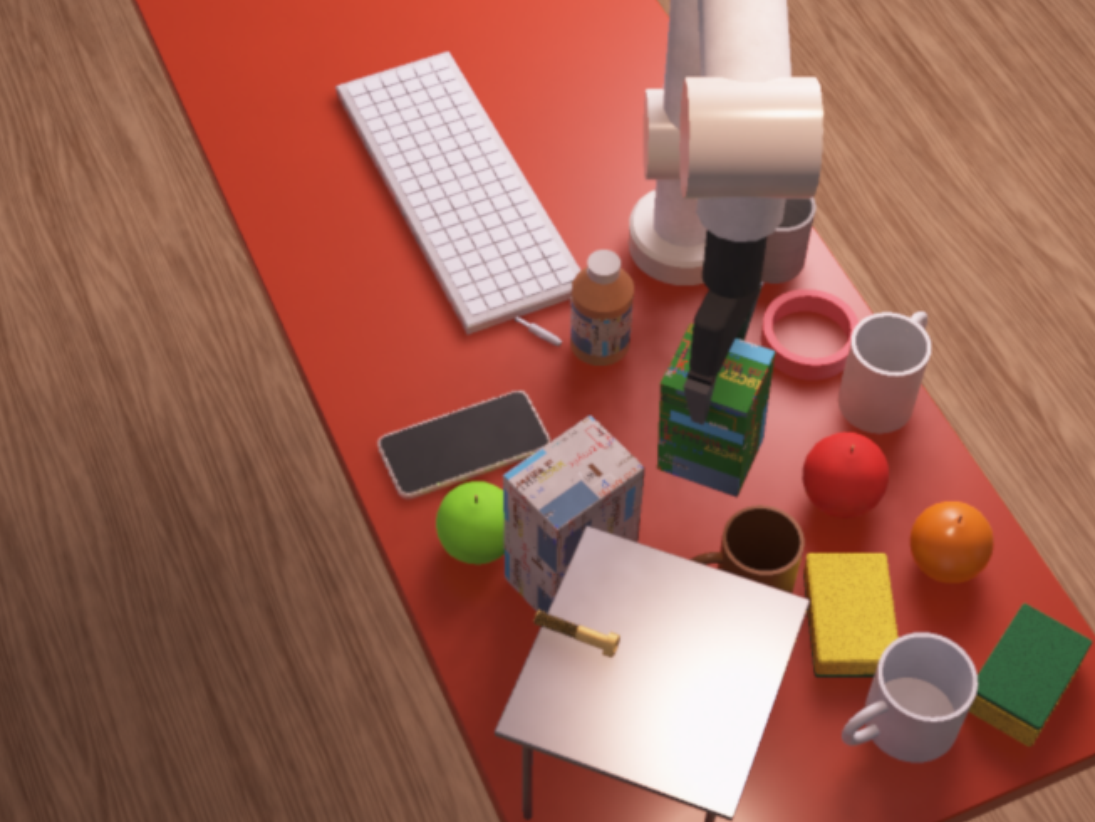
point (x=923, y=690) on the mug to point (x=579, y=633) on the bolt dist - 1 foot
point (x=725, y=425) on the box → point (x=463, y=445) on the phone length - 1 foot
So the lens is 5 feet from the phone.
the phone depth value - 5 feet
